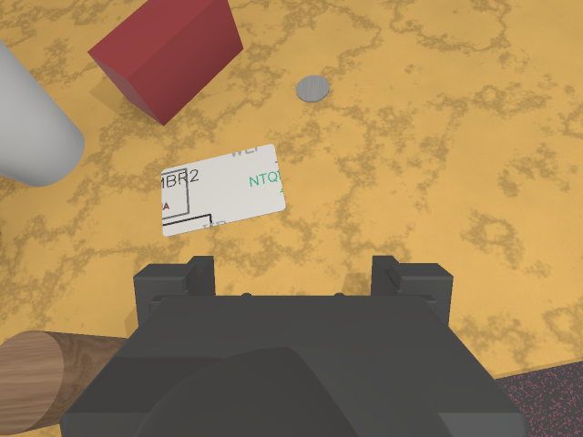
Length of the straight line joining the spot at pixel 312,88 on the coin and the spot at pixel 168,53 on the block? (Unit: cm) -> 10.5
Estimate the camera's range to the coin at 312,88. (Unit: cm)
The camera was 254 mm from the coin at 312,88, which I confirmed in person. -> 25.4
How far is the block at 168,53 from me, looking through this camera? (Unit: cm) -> 23.2
